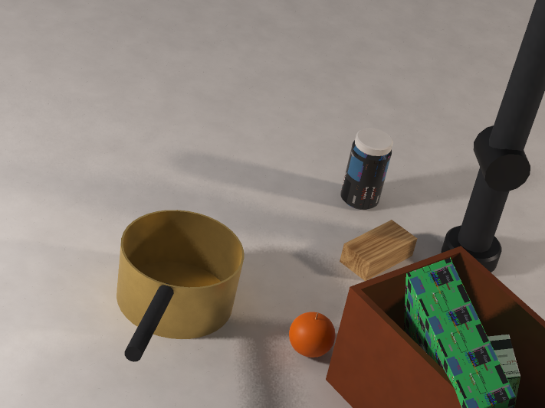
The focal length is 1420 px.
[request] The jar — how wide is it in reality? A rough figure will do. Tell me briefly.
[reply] roughly 6 cm
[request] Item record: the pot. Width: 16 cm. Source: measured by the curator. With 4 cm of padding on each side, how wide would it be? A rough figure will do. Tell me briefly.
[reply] That would be 24 cm.
